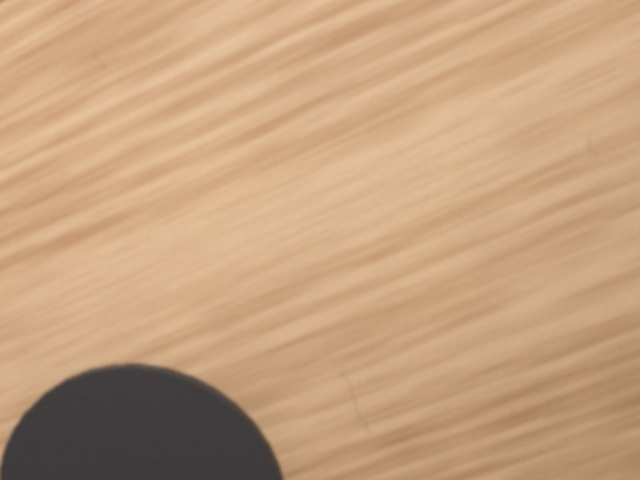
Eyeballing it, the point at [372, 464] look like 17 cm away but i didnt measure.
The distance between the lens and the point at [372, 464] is 18.8 cm.
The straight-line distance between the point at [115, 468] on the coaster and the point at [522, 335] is 12.2 cm.
